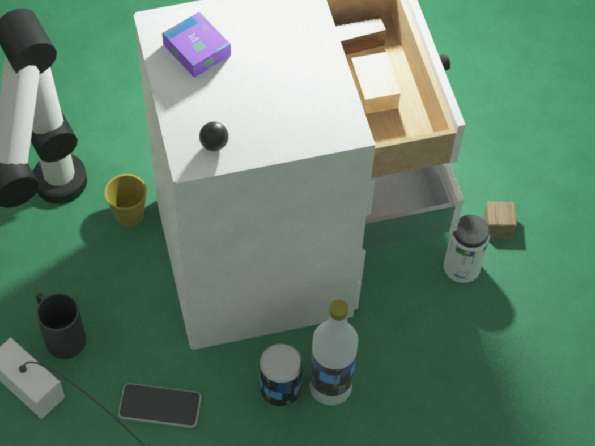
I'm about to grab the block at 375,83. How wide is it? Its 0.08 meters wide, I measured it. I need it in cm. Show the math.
True size ~ 8.0 cm (given)
No estimate is needed, so the answer is 8.0 cm.
